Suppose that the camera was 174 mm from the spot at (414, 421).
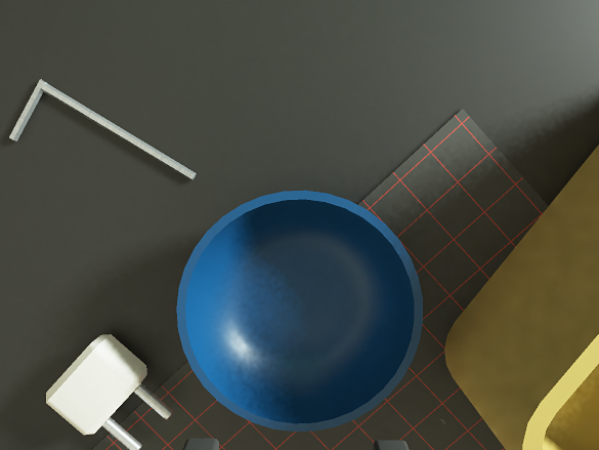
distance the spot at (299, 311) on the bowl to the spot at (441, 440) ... 60 mm.
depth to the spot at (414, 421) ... 174 mm.
